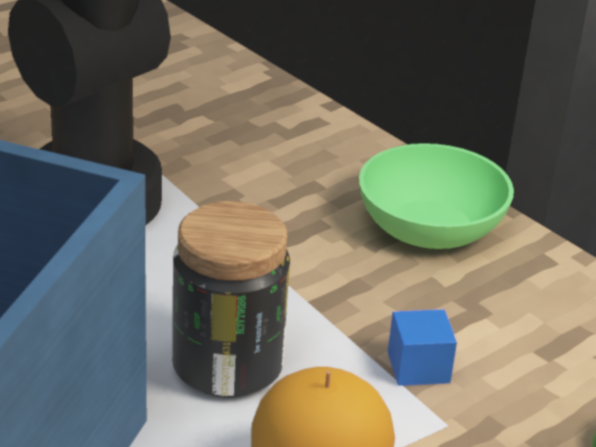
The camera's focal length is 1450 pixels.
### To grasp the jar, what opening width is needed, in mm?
I'd put it at 66 mm.

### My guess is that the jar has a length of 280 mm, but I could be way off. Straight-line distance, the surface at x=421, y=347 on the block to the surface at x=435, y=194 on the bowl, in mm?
~209 mm

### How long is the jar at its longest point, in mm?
around 116 mm

